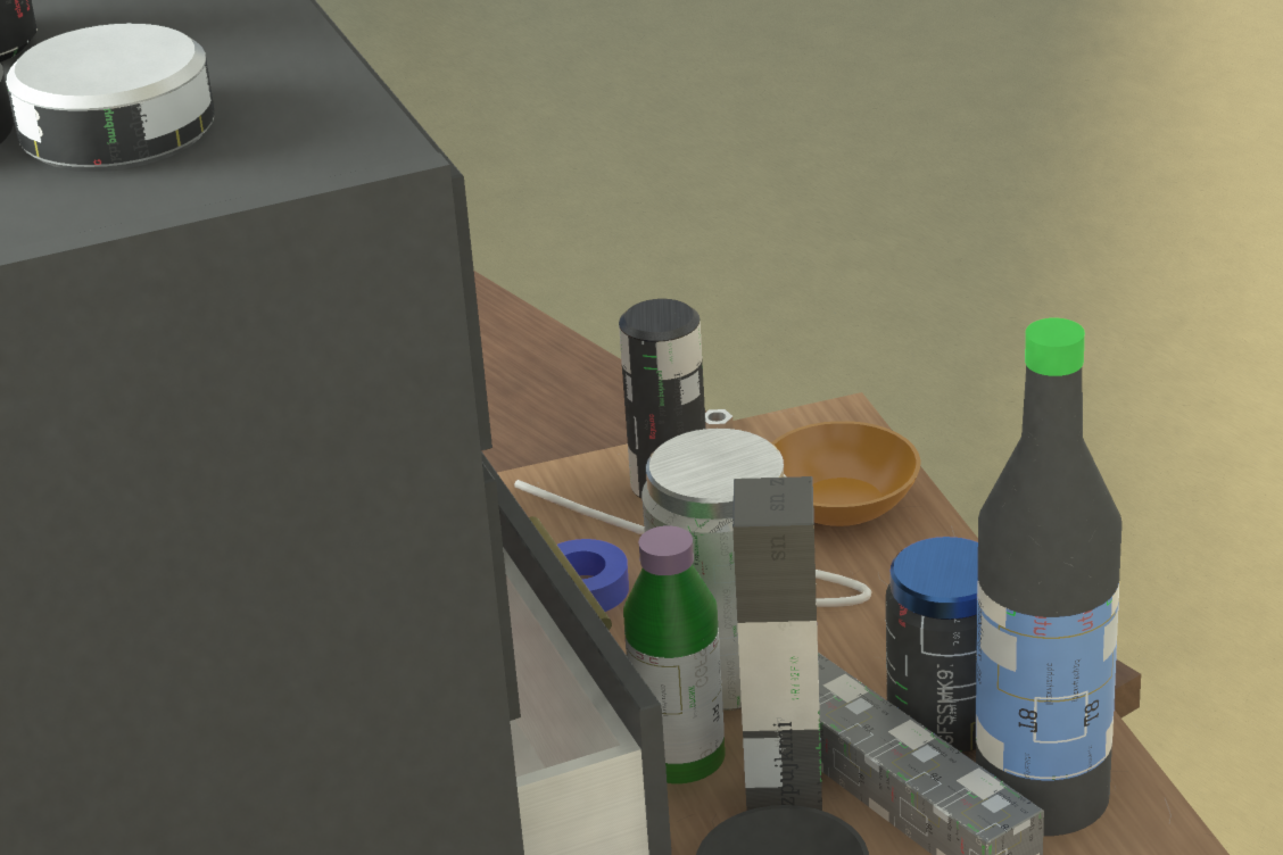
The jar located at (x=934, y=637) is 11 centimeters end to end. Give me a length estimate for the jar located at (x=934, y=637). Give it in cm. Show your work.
True size ≈ 11.0 cm (given)
Answer: 11.0 cm
